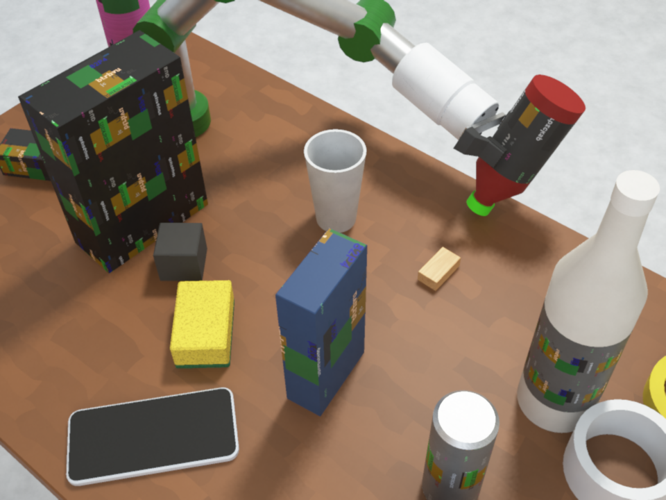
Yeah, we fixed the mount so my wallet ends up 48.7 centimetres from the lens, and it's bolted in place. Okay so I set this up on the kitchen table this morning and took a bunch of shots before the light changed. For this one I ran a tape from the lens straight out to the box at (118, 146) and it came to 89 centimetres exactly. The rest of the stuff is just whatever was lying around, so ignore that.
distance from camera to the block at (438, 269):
97.1 centimetres
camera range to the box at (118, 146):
89 centimetres
